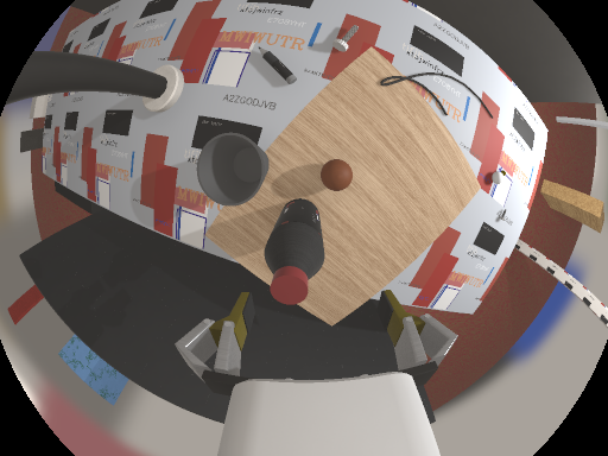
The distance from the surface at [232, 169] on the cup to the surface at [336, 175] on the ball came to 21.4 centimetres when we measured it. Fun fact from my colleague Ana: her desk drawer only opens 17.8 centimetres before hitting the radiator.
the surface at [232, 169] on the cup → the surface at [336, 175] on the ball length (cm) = 21.4
